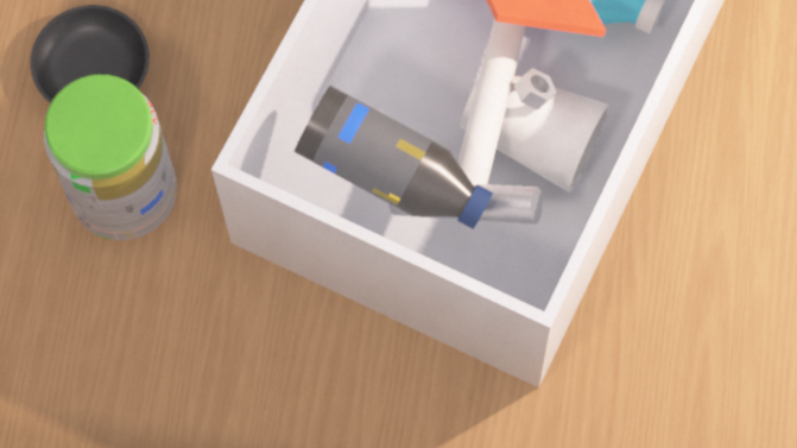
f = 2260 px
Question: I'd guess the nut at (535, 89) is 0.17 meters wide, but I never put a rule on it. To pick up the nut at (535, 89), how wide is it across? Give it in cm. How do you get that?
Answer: Distance: about 168.2 cm
Endpoints: (522, 76), (548, 102)
Size in pixels = sqrt((548 - 522)^2 + (102 - 76)^2) = 37 px
Actual size = distance * size in pixels / focal length = 168.2 * 37 / 2260 = 2.8 cm
